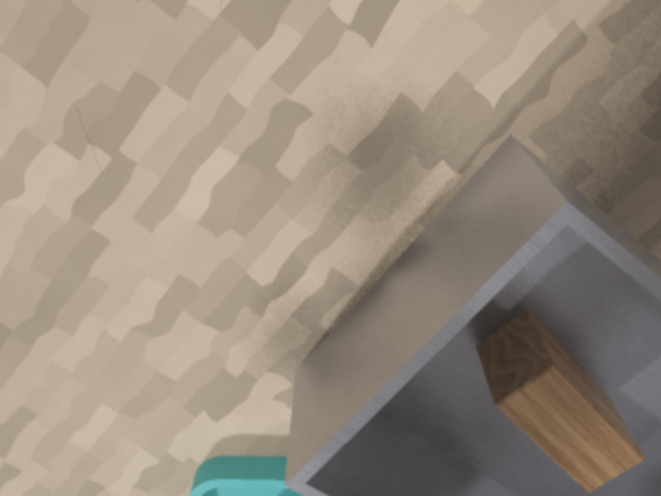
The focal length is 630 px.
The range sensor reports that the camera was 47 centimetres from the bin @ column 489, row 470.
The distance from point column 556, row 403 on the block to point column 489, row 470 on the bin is 13.3 centimetres.
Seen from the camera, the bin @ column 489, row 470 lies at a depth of 47 centimetres.
